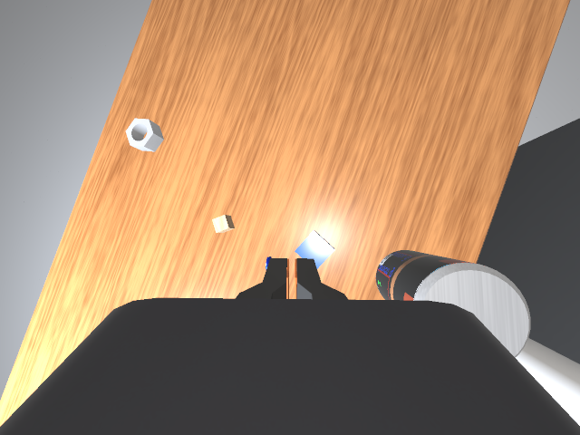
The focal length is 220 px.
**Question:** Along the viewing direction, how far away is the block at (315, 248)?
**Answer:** About 0.244 meters from the camera.

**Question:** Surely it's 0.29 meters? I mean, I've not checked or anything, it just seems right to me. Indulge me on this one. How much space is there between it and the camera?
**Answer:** 0.244 meters, roughly.

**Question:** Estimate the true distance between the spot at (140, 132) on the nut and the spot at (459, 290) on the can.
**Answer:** It's about 0.405 meters.

